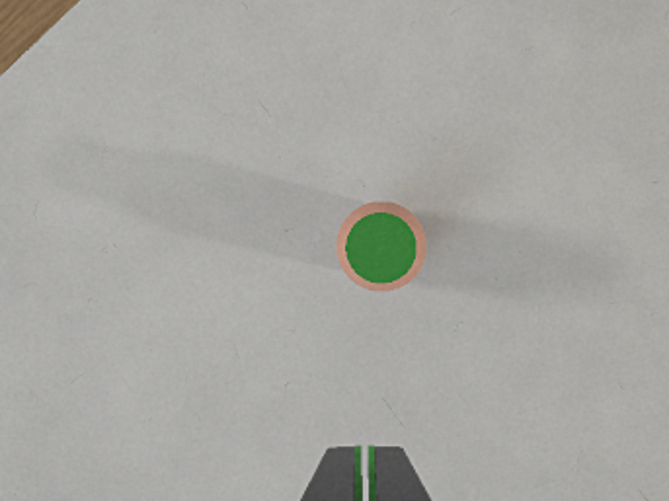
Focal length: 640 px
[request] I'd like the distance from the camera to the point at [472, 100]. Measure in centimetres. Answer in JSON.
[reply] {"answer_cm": 39.1}
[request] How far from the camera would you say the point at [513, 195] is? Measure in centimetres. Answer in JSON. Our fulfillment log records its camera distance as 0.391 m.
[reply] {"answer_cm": 39.1}
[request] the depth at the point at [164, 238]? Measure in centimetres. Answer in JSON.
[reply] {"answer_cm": 40.8}
